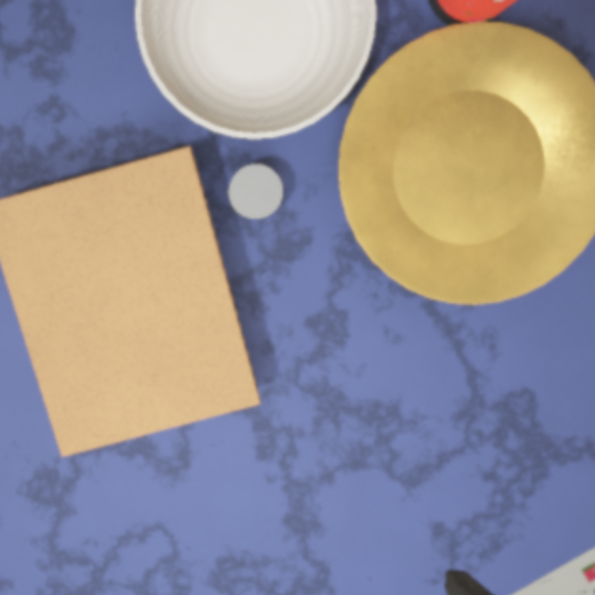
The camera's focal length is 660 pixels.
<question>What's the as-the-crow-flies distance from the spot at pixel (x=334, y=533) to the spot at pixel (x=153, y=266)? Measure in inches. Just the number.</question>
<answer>9</answer>
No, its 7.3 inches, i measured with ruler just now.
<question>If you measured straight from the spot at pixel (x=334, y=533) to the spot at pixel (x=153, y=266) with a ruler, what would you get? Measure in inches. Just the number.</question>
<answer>7.3</answer>
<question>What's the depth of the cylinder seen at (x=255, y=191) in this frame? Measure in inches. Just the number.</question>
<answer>13</answer>
